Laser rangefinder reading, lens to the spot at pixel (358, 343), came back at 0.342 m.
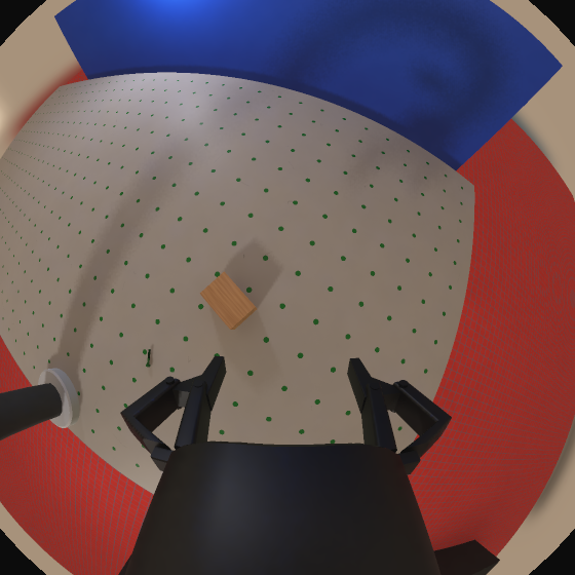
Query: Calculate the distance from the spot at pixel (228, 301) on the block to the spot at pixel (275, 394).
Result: 0.154 m
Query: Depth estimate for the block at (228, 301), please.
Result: 0.301 m
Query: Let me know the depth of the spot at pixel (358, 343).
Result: 0.342 m
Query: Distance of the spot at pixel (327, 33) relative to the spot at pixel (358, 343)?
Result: 0.758 m
